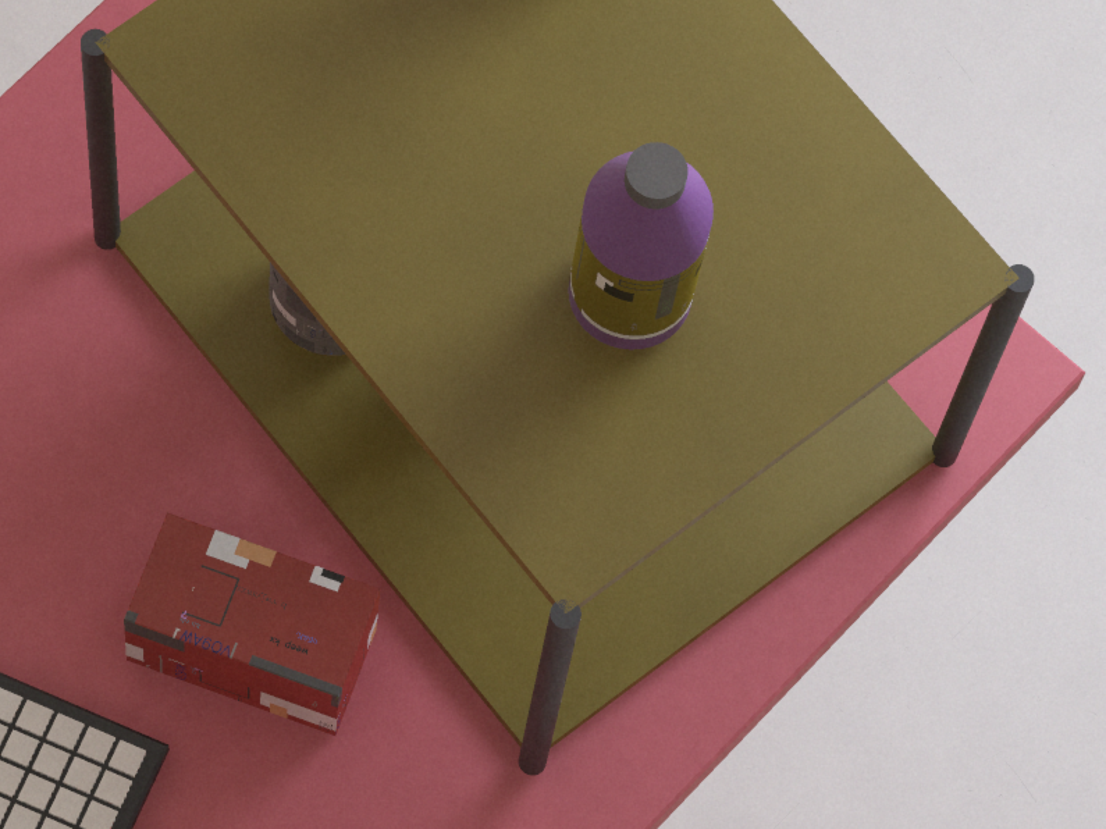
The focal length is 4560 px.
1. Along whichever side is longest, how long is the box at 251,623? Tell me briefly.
Around 0.4 ft long.
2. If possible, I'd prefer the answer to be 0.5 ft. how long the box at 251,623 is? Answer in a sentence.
That's around 0.4 ft.
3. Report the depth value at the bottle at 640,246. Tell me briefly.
Close to 7.4 ft.
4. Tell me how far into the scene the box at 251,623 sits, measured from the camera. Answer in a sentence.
I'd say 8.2 ft.
